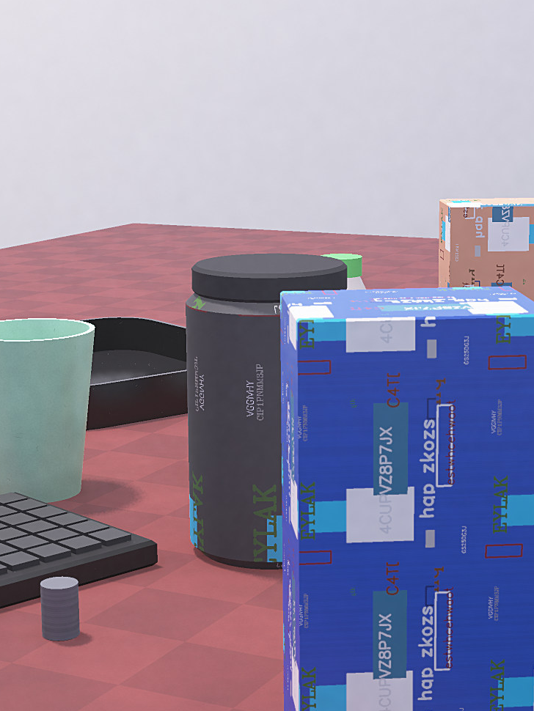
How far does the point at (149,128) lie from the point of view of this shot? 3843 mm.
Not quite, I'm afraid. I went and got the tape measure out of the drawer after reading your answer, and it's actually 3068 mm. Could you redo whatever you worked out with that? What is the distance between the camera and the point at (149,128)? 3068 mm.
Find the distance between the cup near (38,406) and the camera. 750 mm.
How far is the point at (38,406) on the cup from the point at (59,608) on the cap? 180 mm.
